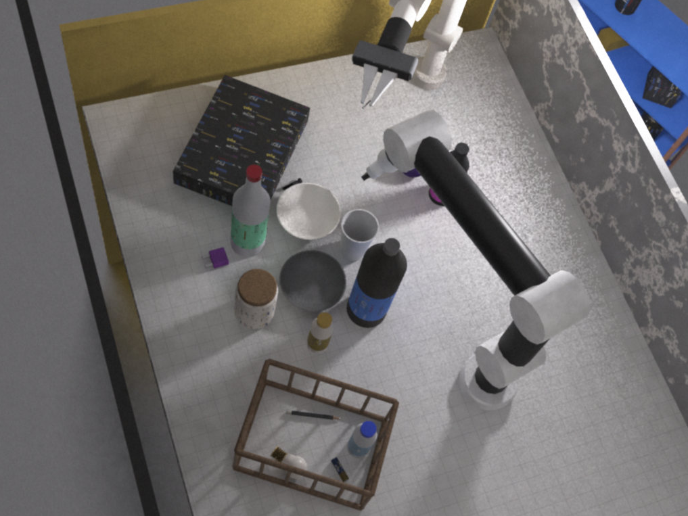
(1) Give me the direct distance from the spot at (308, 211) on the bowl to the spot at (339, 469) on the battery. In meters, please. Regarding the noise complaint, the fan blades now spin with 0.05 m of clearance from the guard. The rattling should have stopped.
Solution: A string stretched from the spot at (308, 211) on the bowl to the spot at (339, 469) on the battery would measure 0.59 m.
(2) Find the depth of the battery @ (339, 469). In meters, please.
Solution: Along the camera's viewing axis, the battery @ (339, 469) is 1.88 m out.
